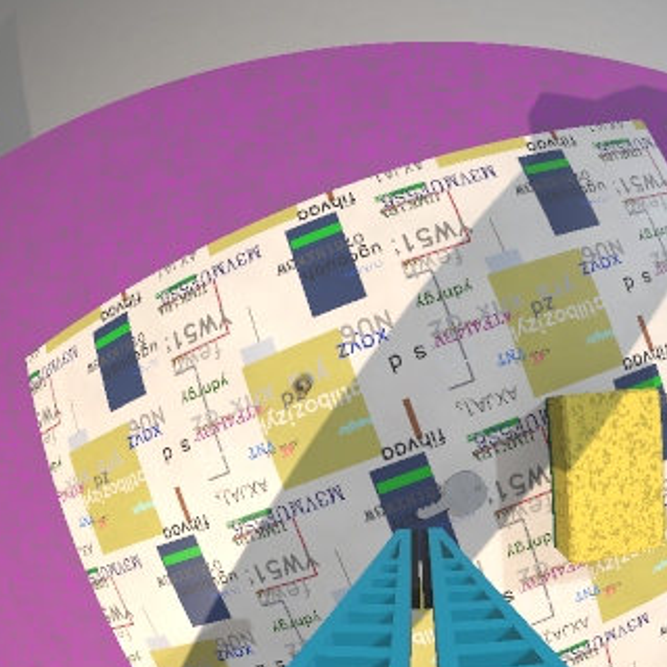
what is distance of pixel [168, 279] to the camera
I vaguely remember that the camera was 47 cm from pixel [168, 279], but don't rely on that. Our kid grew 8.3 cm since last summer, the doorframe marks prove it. 29.9 cm.
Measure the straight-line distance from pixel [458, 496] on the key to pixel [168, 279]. 24 cm.
